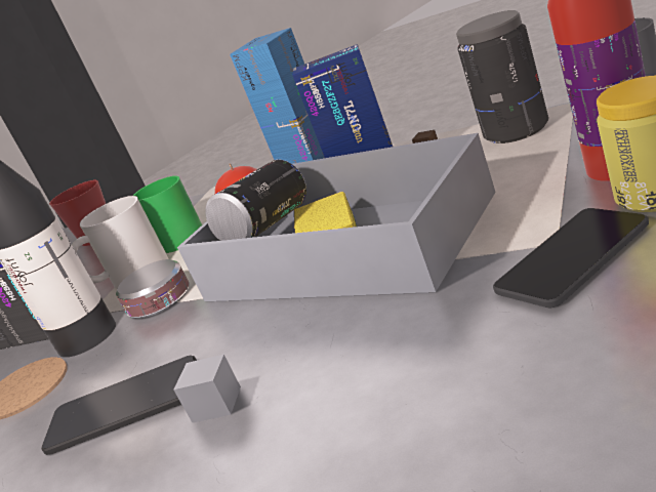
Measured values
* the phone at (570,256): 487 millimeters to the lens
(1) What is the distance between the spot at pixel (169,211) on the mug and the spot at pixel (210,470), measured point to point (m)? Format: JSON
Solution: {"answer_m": 0.375}
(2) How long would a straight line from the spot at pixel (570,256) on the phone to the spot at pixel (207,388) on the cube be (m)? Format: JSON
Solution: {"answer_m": 0.248}
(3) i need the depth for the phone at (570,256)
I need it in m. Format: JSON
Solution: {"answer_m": 0.487}
